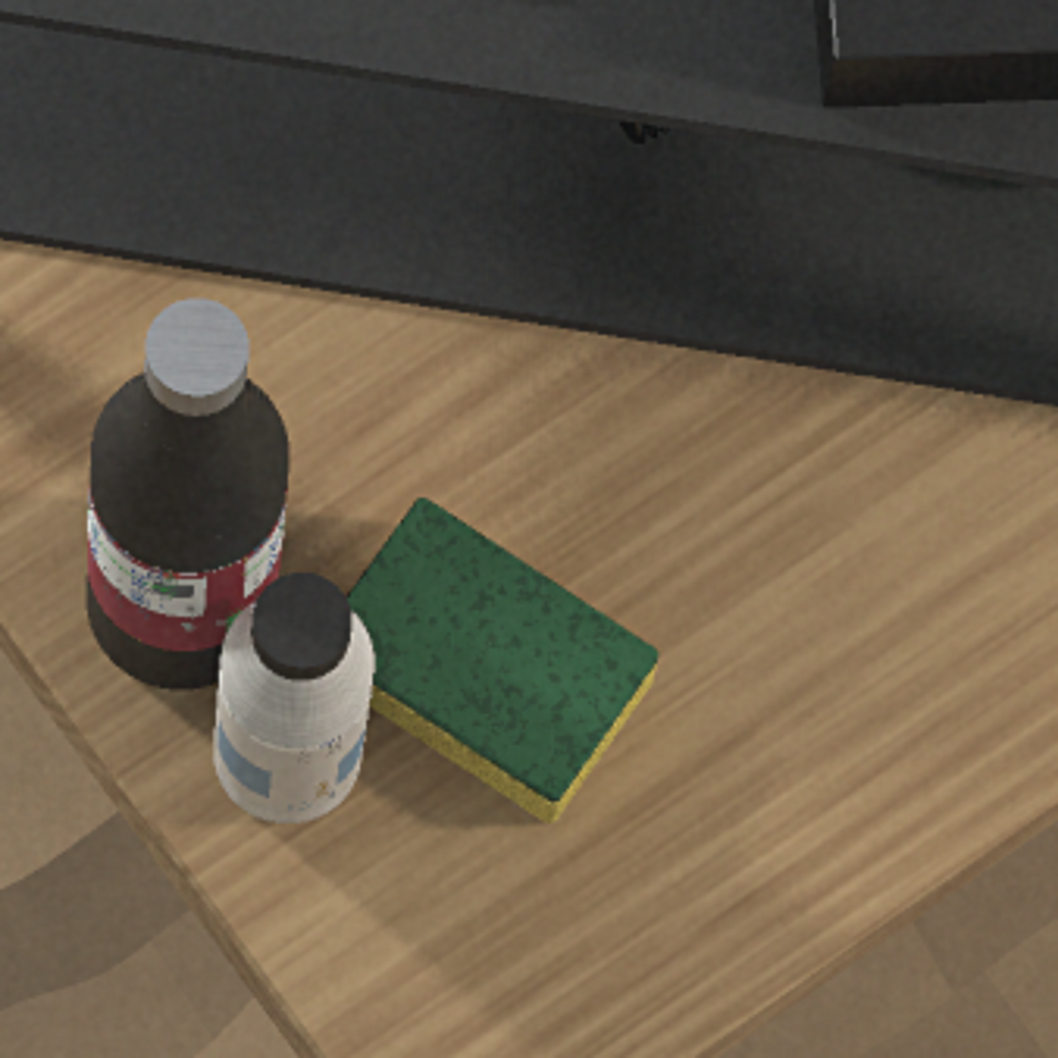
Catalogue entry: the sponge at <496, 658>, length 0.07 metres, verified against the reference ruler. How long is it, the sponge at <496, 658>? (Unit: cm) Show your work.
Real size ≈ 7.0 cm, as given
So the length is 7.0 cm.
